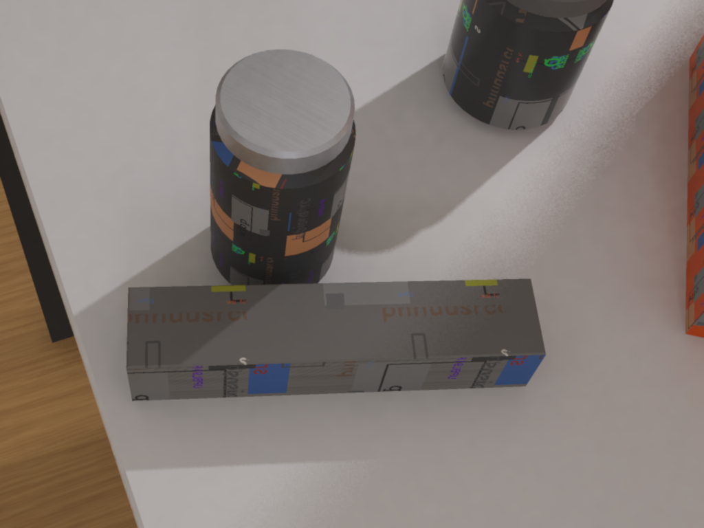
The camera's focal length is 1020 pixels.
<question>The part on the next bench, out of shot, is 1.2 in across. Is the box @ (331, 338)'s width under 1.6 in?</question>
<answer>no</answer>
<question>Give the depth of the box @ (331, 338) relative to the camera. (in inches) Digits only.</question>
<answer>18.6</answer>
